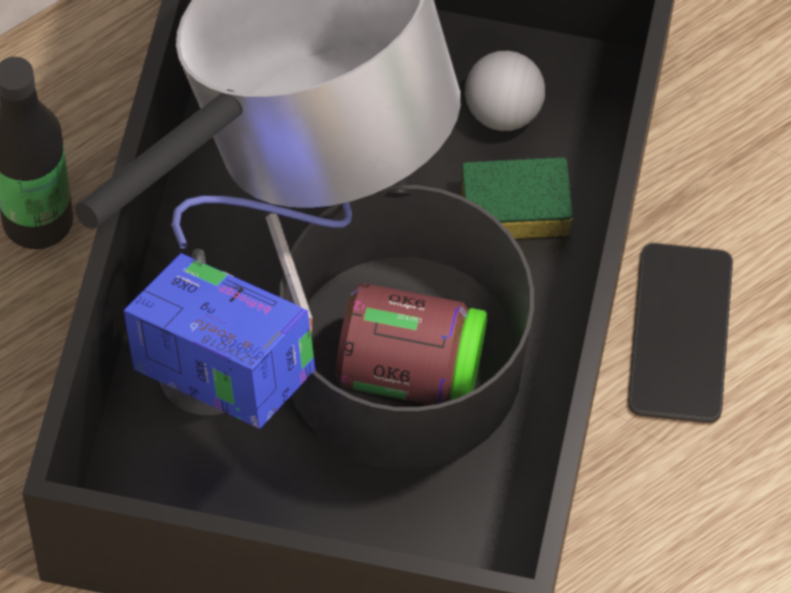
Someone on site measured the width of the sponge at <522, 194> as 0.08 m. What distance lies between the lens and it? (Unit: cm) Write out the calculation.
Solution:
Actual span ≈ 8.0 cm (given)
Edges: (471, 201), (570, 196)
Apparent span = √((570 − 471)² + (201 − 196)²) = 99 px
Focal length ≈ 3300 px
Distance from the camera = focal length × actual span / apparent span = 3300 × 8.0 / 99 = 266.7 cm
